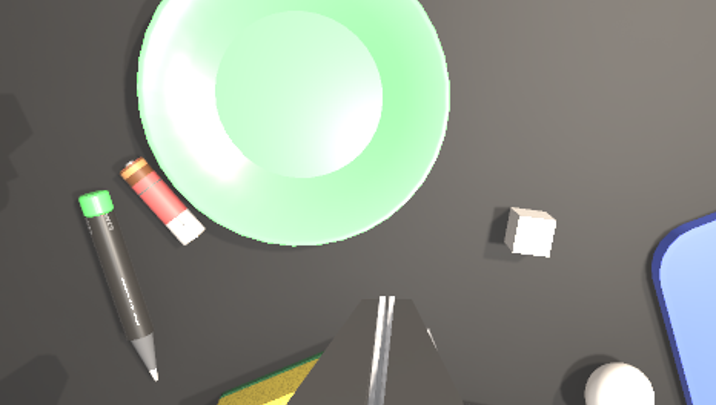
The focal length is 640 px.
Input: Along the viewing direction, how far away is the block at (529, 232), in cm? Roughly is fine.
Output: roughly 34 centimetres
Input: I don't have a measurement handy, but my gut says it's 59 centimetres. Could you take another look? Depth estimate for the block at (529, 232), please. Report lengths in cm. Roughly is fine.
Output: roughly 34 centimetres
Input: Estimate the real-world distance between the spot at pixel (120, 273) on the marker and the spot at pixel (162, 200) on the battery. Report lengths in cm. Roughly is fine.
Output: roughly 5 centimetres
